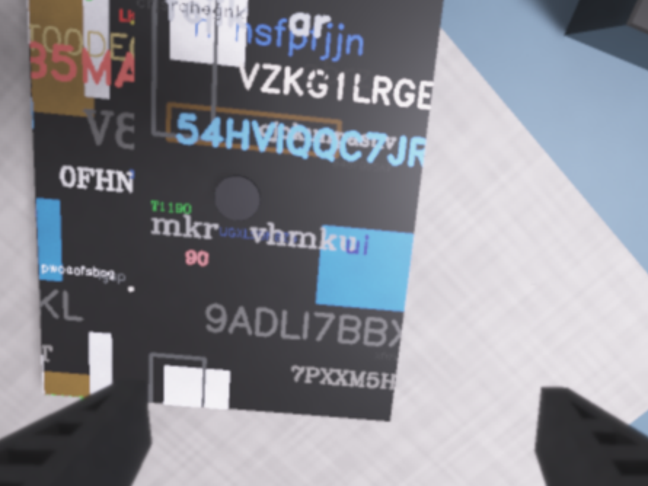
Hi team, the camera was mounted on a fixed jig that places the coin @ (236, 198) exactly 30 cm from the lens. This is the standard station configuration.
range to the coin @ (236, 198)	30 cm
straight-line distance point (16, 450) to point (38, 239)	24 cm
